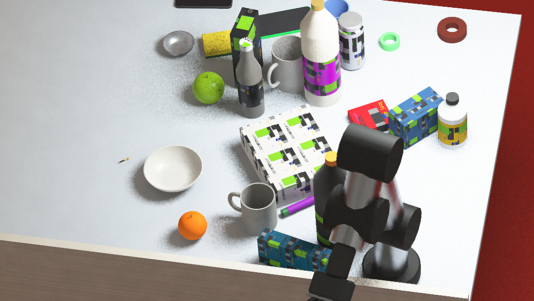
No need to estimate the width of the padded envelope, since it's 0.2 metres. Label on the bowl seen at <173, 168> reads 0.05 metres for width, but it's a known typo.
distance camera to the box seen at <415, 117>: 5.23 metres
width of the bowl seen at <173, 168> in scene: 0.14 metres
